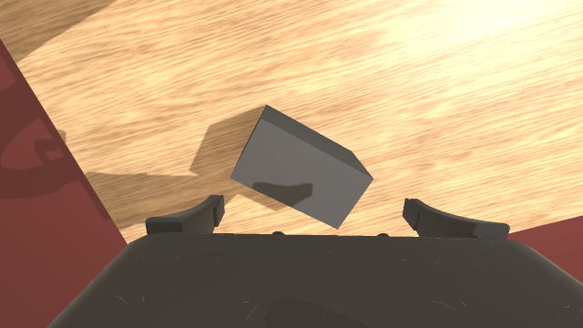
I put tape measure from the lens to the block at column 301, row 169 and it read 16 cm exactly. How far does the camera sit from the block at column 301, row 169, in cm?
16
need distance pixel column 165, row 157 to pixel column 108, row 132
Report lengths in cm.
4.5
